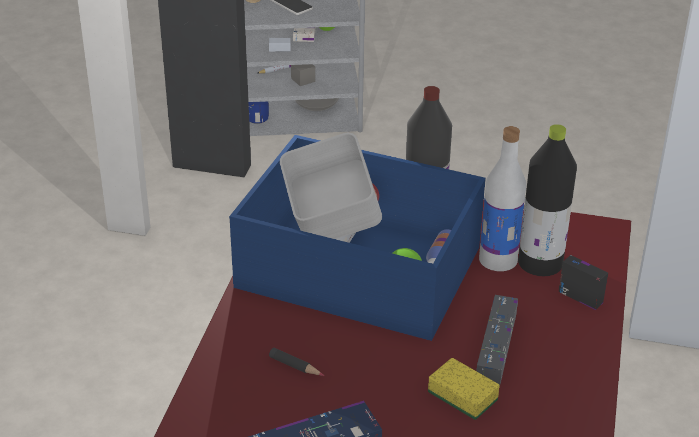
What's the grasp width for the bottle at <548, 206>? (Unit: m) The width across the bottle at <548, 206> works out to 0.09 m.
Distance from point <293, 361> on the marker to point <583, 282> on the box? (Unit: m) Point <583, 282> on the box and point <293, 361> on the marker are 0.57 m apart.
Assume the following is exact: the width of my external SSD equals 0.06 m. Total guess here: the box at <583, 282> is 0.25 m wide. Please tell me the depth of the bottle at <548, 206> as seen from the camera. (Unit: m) Along the camera's viewing axis, the bottle at <548, 206> is 2.31 m out.
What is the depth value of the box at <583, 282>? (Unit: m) The camera sees the box at <583, 282> at a depth of 2.32 m.
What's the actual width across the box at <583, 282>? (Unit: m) The physical width of the box at <583, 282> comes out to 0.09 m.
